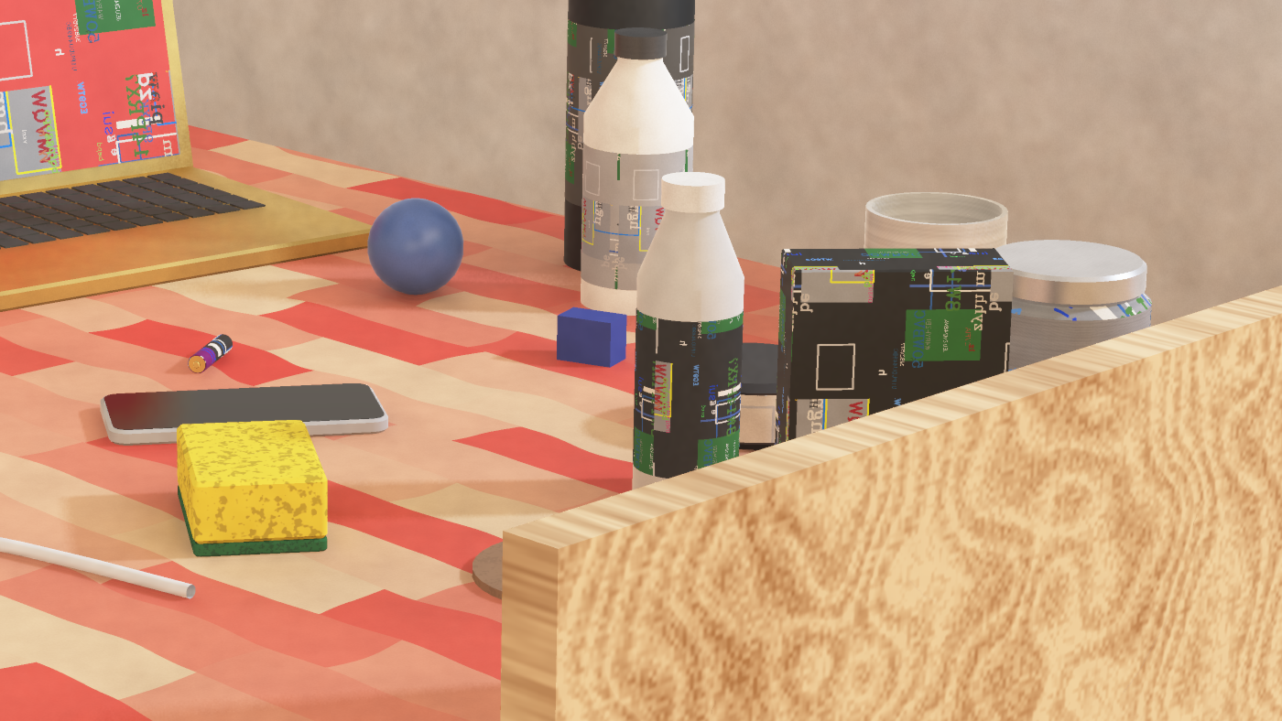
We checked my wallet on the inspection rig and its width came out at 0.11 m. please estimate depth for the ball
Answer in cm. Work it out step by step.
Actual size ≈ 5.5 cm
Edge pixels: (367, 246), (462, 246)
Size in the image = 462 - 367 = 95 px
Focal length ≈ 3540 px
Depth = focal length × actual size / size in the image = 3540 × 5.5 / 95 = 204.9 cm
